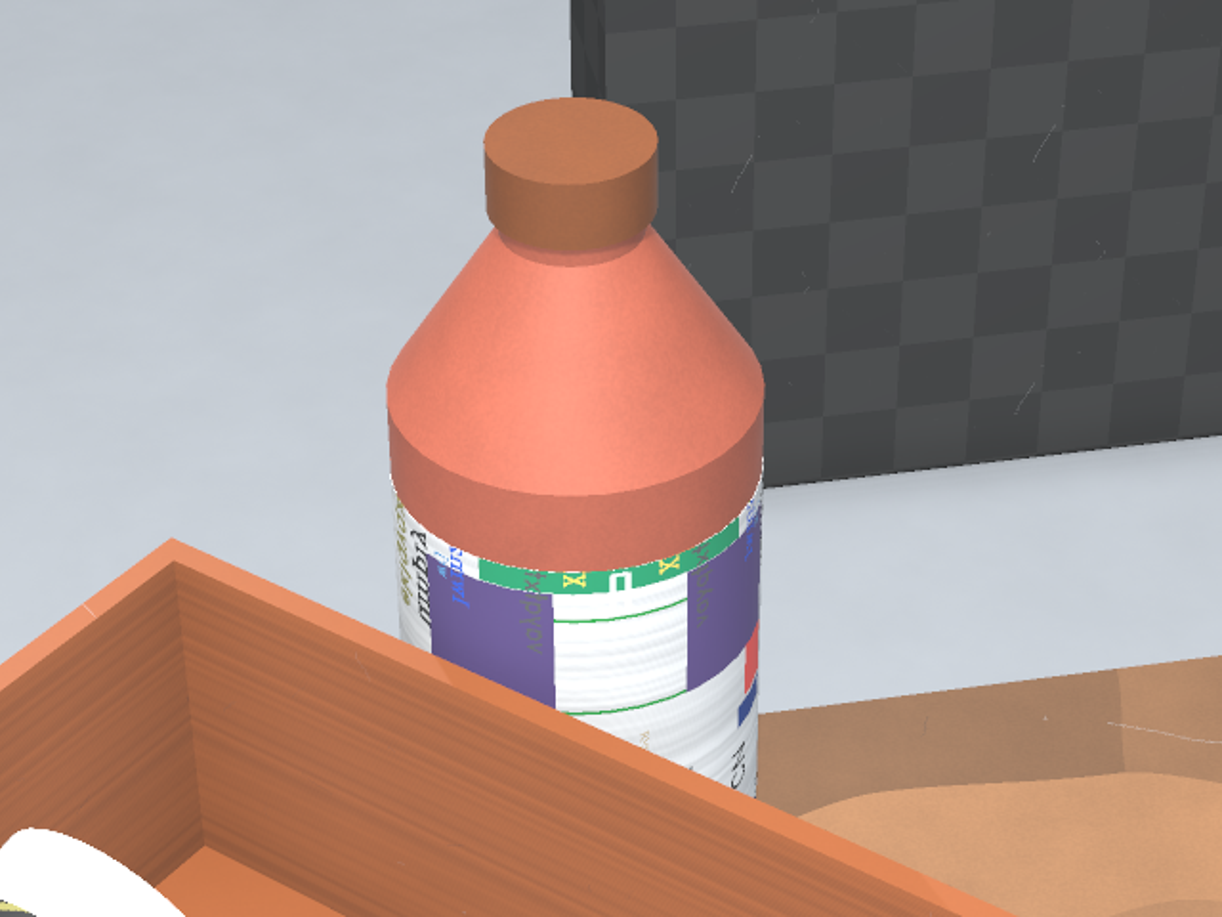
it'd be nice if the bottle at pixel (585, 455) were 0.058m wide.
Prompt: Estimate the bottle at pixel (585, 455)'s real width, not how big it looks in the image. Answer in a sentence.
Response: The width of the bottle at pixel (585, 455) is 0.066m.

